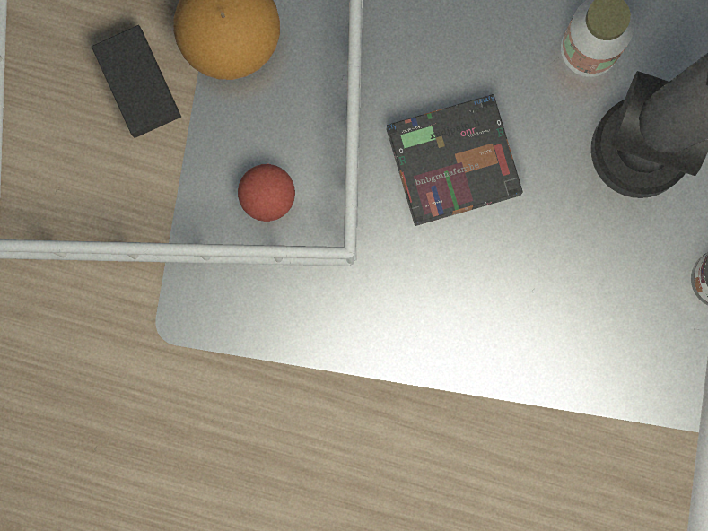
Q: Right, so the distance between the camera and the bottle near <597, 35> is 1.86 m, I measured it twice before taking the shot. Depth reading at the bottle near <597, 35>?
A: 1.86 m
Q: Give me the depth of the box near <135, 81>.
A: 1.98 m
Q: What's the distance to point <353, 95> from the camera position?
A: 1.91 m
